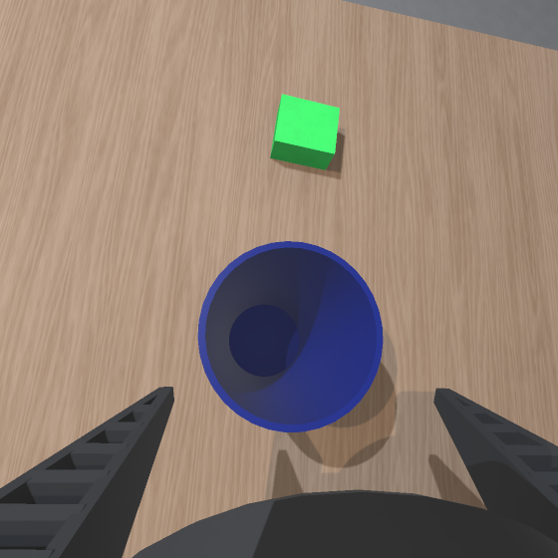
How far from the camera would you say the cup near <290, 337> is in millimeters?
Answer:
246 millimeters.
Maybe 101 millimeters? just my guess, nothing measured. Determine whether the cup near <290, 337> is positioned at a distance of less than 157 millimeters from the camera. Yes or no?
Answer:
No.
